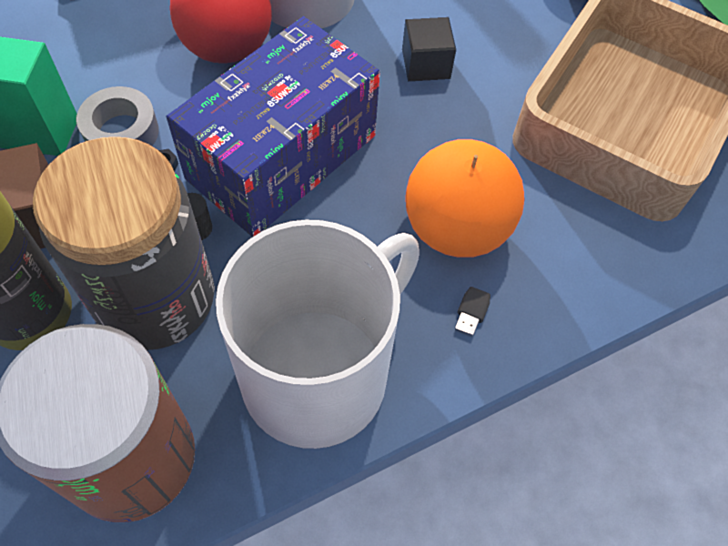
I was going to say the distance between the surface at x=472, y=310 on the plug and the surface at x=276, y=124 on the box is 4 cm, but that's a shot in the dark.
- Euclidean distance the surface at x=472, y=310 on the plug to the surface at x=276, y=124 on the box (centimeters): 17
